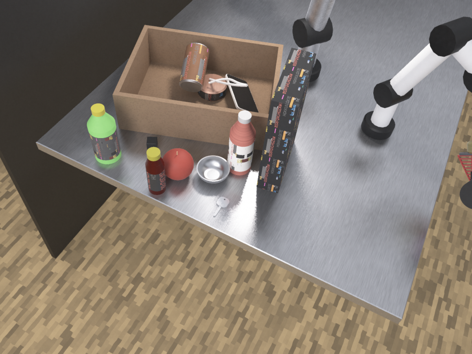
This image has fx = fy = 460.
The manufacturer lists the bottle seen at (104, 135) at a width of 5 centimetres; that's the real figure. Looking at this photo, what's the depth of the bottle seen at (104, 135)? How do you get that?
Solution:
Real span: about 5.0 cm (as stated)
Opposite edges: (90, 137), (116, 130)
Span in pixels = sqrt((116 - 90)^2 + (137 - 130)^2) = 27 px
Depth = focal length * real span / span in pixels = 460 * 5.0 / 27 = 85.2 cm
